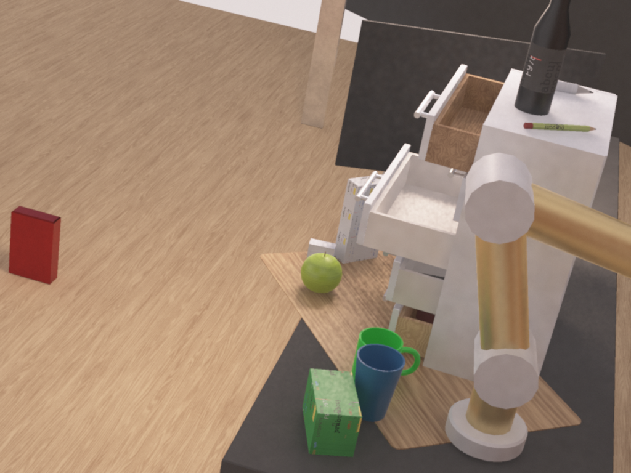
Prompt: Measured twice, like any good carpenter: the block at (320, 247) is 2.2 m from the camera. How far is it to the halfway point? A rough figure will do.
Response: 1.1 m

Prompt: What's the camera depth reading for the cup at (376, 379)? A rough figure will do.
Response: approx. 1.7 m

